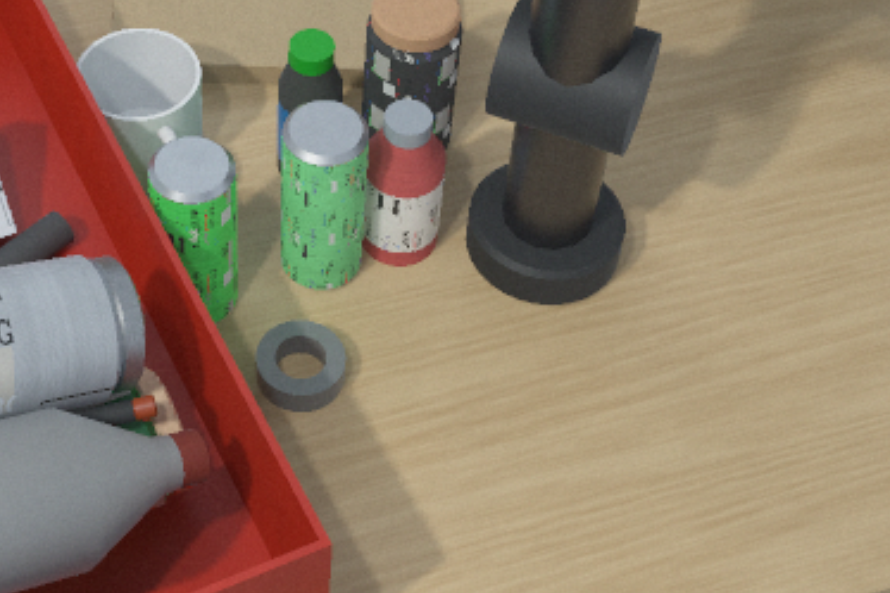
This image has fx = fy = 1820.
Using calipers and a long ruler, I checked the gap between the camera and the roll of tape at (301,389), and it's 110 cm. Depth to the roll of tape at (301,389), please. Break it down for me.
Distance from the camera = 110.0 cm, as given
There's nothing to calculate: the depth is 110.0 cm.
